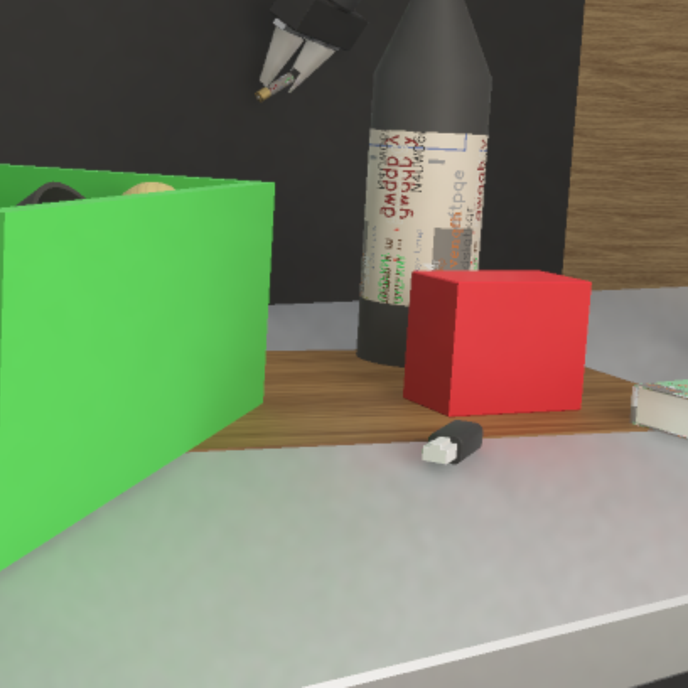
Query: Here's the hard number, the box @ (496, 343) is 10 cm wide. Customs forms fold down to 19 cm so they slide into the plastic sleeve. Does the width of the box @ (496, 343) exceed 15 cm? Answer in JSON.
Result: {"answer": false}
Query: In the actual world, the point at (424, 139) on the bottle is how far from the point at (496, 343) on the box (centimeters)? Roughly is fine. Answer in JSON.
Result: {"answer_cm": 17}
